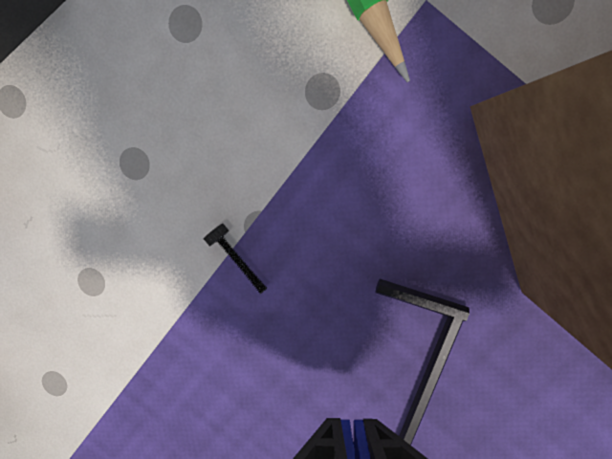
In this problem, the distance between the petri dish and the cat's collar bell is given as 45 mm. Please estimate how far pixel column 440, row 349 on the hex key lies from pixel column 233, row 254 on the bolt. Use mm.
In the real scene, pixel column 440, row 349 on the hex key and pixel column 233, row 254 on the bolt are separated by 65 mm, point to point.

